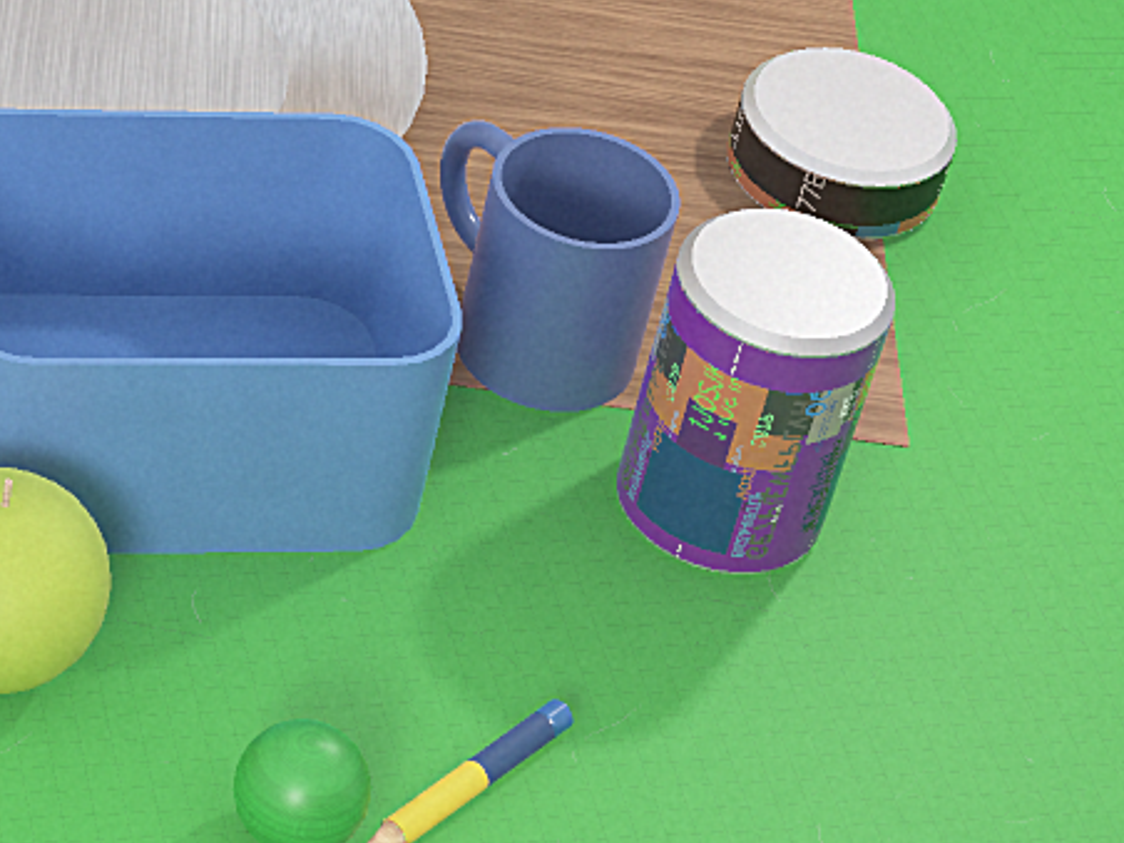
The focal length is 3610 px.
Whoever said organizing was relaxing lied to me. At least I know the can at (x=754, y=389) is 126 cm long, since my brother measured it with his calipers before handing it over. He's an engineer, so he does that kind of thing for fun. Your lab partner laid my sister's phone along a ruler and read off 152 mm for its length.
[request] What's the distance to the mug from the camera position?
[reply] 1263 mm, roughly.
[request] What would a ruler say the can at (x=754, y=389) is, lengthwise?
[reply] That 126 cm doesn't fit this picture. I'd estimate 126 mm.
